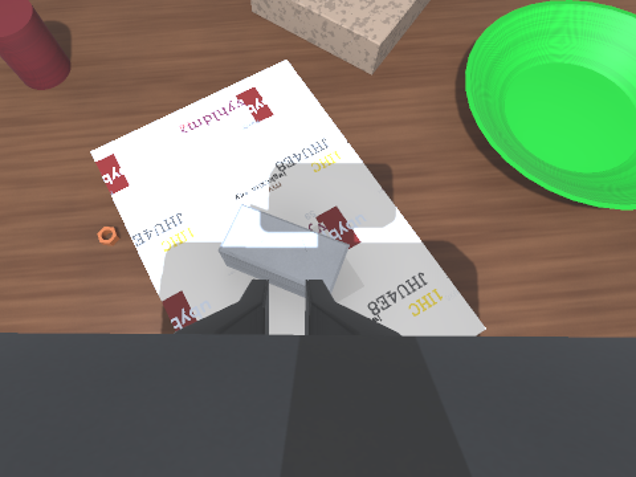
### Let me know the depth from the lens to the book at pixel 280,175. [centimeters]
22.7 centimeters

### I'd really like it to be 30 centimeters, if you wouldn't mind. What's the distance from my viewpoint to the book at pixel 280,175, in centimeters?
22.7 centimeters

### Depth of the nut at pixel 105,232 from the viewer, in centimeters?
21.4 centimeters

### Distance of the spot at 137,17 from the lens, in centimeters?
27.2 centimeters

